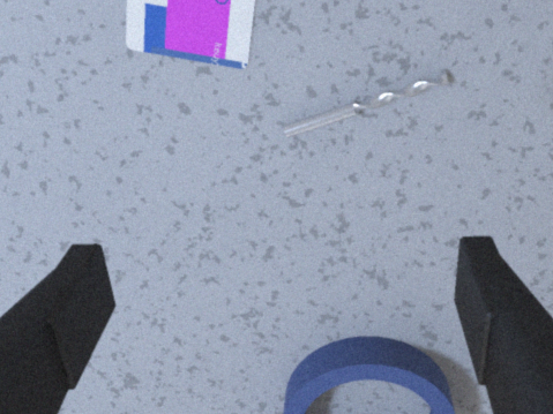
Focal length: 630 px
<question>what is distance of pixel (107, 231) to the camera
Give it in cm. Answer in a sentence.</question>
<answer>Measured from the camera, pixel (107, 231) is 32.7 cm away.</answer>
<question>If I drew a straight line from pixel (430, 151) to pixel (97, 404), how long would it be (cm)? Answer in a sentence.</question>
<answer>Measured in 3D, the distance from pixel (430, 151) to pixel (97, 404) is 24.8 cm.</answer>
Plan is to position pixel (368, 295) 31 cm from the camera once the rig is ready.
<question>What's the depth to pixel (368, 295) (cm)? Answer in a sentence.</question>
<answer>The depth of pixel (368, 295) is 33 cm.</answer>
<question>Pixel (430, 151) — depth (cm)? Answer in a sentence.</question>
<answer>Pixel (430, 151) is at a depth of 29.2 cm.</answer>
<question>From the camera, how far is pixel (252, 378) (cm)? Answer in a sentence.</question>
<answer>The scene depth at pixel (252, 378) is 36.2 cm.</answer>
